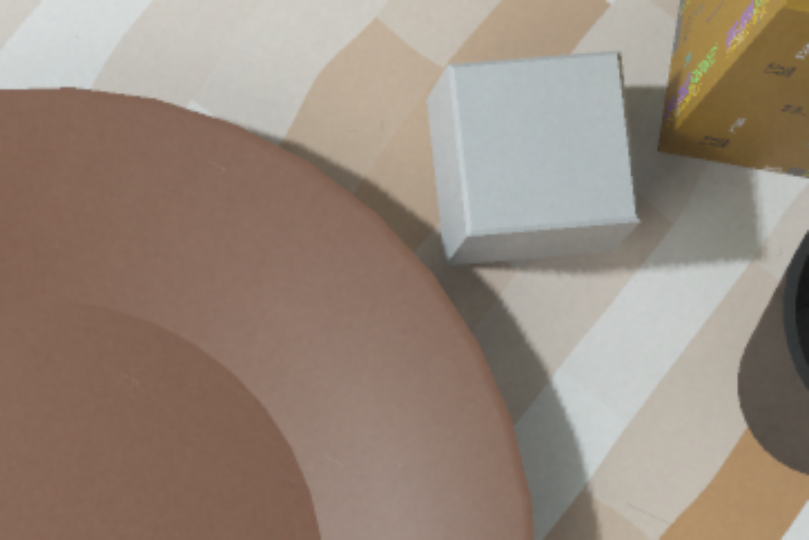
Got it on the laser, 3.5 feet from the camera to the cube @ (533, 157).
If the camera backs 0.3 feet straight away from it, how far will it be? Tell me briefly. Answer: Going by the figure you gave, it's 3.8 feet.
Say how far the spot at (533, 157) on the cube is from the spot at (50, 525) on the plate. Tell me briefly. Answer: It comes to 0.4 feet.
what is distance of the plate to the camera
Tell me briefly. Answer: That's 3.5 feet.
